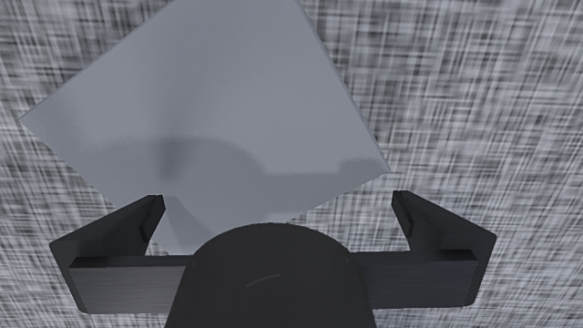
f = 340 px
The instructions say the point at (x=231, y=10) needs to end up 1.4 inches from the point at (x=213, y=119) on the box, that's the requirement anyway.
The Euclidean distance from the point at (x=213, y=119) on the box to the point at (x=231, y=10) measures 1.7 inches.
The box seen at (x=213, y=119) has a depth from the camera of 5.8 inches.
